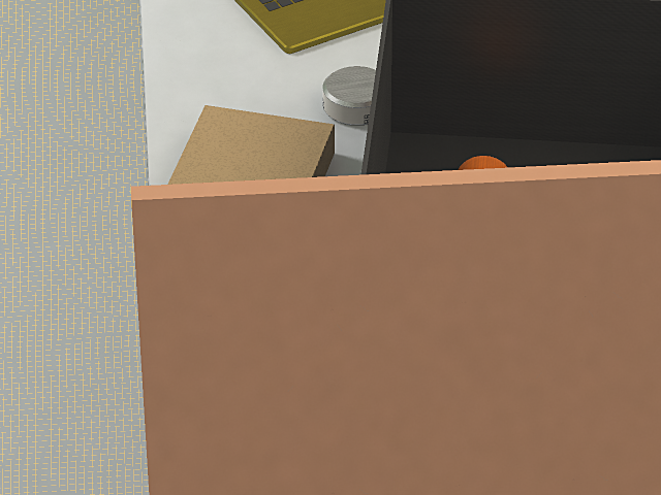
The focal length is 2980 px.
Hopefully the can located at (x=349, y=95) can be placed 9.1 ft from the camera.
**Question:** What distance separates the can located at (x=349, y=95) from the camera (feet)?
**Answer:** 12.1 ft.

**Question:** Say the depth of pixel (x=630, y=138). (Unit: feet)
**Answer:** 12 ft.

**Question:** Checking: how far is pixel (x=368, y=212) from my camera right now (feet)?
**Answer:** 8.7 ft.

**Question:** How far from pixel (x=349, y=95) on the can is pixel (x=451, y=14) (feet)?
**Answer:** 0.6 ft.

